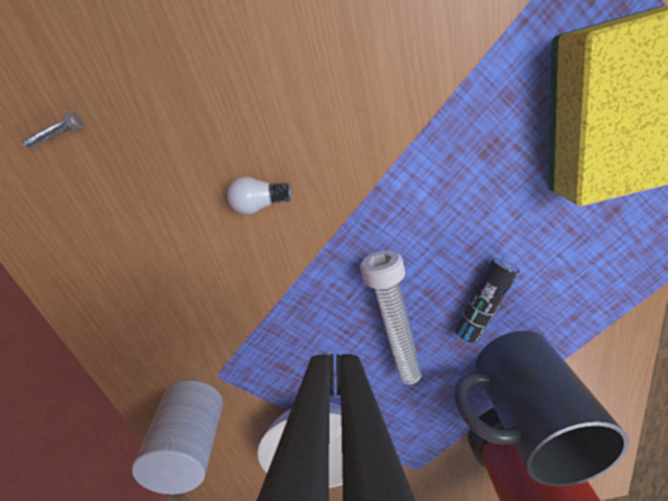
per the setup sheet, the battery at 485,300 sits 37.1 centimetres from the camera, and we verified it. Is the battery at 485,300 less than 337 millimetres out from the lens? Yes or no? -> No
